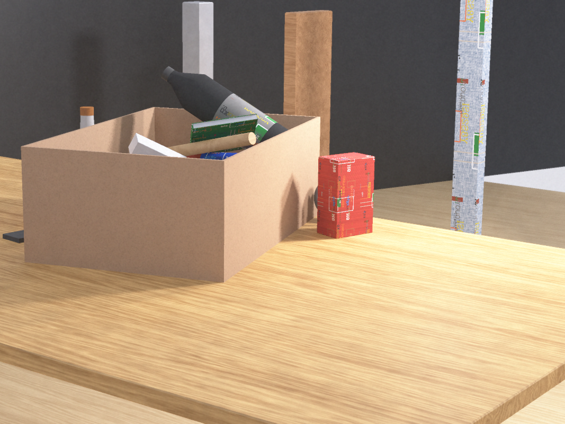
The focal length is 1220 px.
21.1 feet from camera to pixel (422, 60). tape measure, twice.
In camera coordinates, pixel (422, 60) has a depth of 21.1 feet.
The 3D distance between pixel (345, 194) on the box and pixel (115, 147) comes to 1.6 feet.
